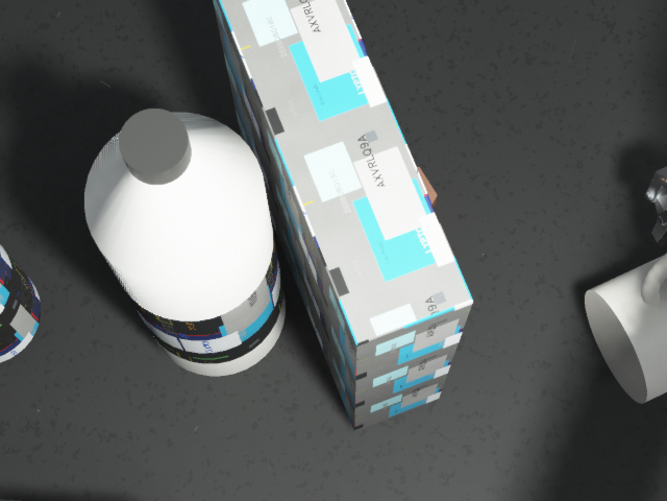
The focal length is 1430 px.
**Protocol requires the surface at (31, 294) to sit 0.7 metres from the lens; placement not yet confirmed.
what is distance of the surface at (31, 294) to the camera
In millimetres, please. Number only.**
885

